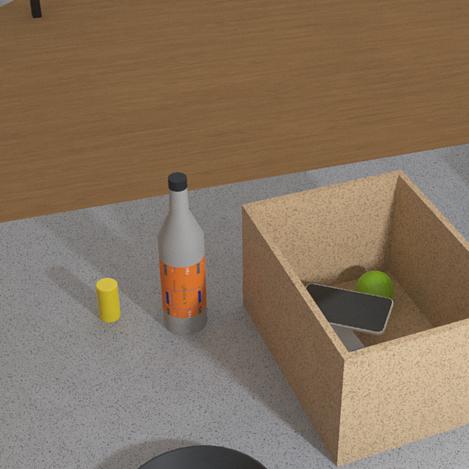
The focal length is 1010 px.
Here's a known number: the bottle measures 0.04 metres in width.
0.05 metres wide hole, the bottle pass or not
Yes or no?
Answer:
Yes
